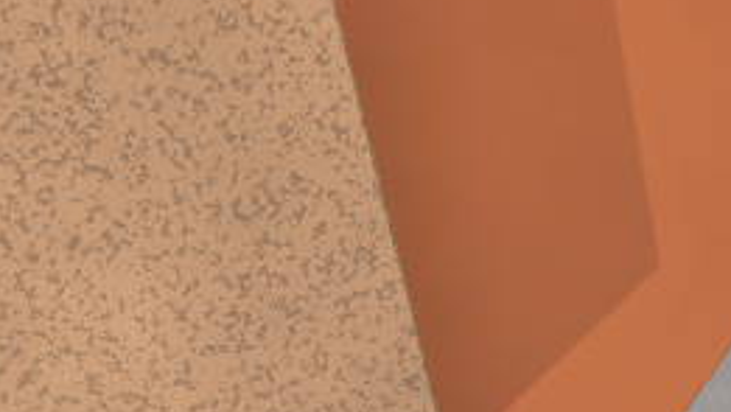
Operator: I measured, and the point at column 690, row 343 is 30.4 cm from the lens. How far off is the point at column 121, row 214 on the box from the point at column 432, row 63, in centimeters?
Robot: 11.7 cm
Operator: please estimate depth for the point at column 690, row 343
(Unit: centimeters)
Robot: 30.4 cm
